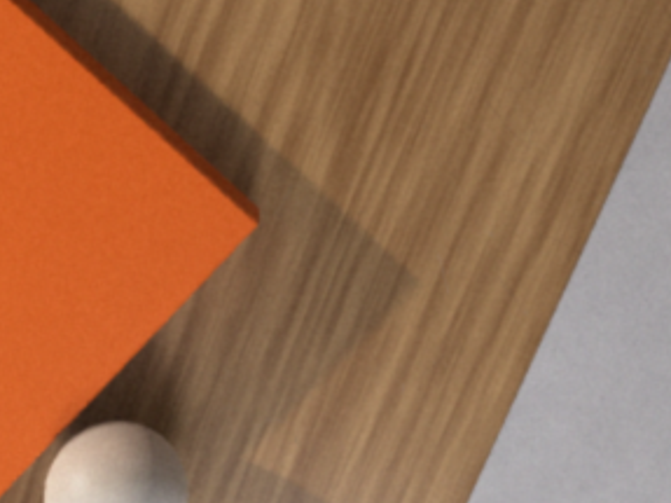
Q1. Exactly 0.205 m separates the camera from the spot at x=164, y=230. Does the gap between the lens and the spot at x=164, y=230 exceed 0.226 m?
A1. No.

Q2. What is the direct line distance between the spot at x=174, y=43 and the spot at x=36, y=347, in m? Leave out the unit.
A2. 0.085

